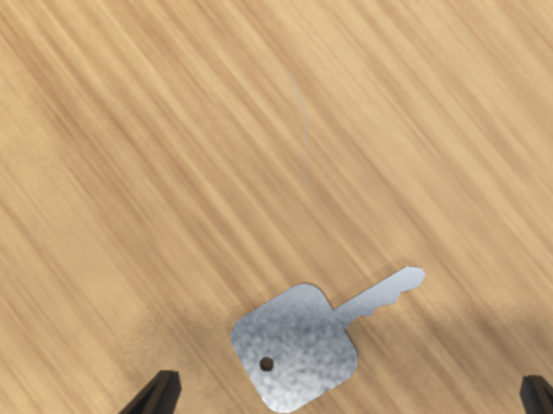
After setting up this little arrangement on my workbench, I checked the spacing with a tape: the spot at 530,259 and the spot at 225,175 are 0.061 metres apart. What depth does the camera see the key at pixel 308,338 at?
0.104 metres
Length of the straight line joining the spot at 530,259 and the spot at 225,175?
0.061 metres
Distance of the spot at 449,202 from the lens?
0.101 metres
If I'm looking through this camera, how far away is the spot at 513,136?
0.099 metres
